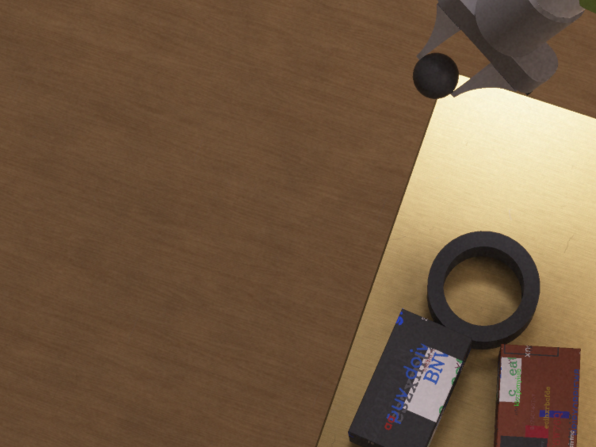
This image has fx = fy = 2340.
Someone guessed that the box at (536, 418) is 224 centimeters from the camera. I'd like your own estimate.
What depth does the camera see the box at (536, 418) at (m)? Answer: 2.14
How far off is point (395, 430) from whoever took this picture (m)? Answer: 2.14
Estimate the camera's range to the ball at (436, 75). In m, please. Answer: 1.99
